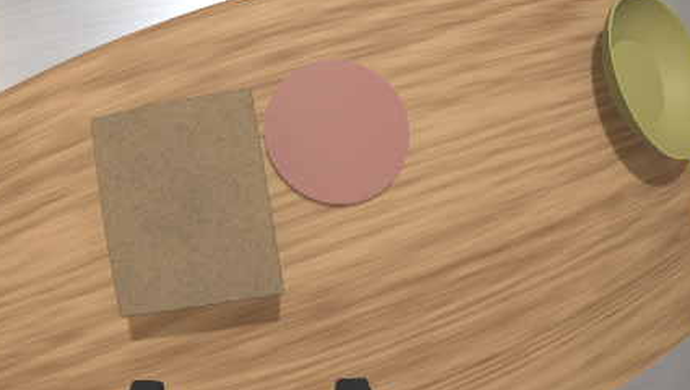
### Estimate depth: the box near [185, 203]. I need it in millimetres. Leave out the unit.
206

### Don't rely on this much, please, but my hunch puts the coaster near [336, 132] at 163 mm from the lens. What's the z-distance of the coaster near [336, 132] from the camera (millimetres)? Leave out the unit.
258

